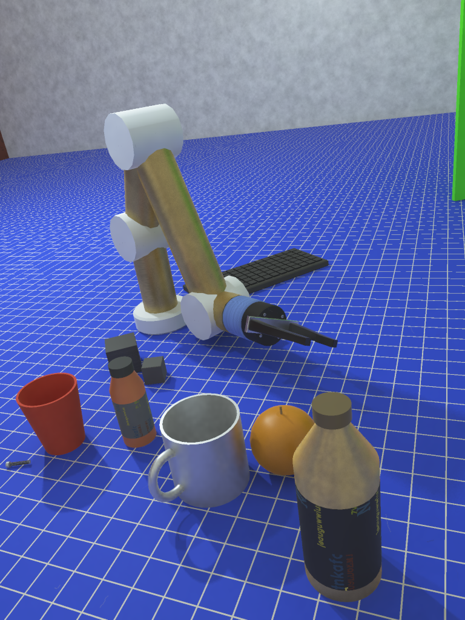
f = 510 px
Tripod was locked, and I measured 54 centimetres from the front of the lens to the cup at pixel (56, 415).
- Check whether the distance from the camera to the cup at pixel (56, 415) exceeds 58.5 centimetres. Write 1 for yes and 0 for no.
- 0
